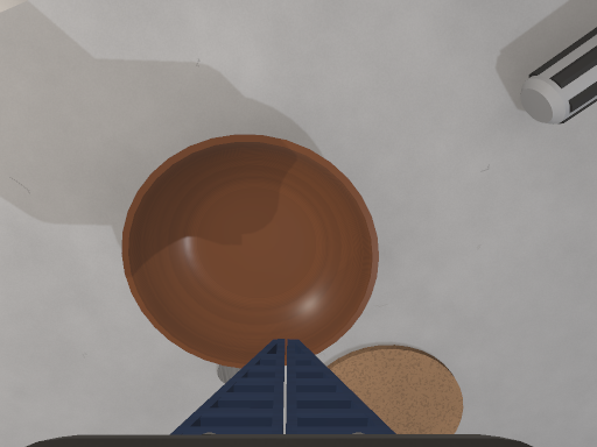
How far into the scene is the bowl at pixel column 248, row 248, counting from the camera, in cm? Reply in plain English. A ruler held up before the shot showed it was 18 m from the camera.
About 18 cm, going by the photo. Is 18 m a typo?
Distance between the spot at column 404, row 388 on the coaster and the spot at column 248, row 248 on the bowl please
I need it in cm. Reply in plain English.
Around 13.3 cm, point to point.
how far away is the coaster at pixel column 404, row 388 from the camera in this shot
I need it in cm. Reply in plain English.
Roughly 21.2 cm.
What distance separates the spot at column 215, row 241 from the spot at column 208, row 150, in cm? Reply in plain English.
Around 5.4 cm, point to point.
